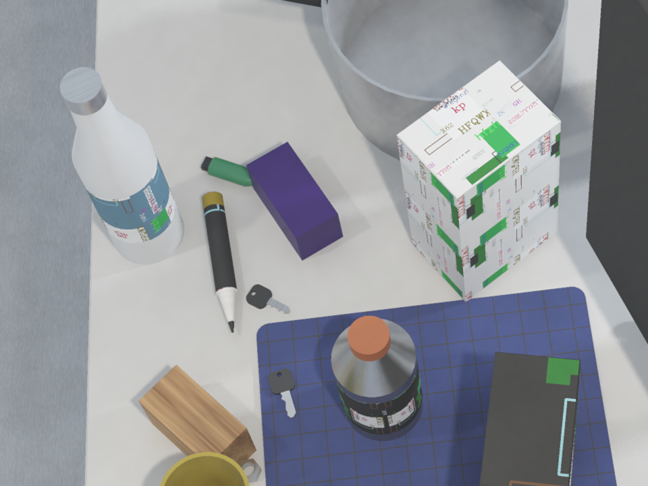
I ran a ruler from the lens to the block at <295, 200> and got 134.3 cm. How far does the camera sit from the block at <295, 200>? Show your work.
Depth = 134.3 cm (from the question)
No estimate is needed, so the answer is 134.3 cm.
